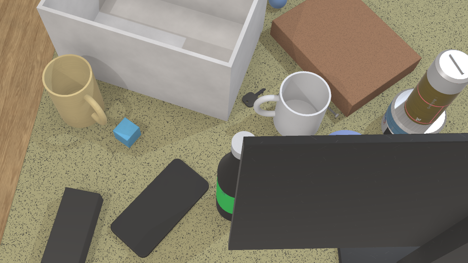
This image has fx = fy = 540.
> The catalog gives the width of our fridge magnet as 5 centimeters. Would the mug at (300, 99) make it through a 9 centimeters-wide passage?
no
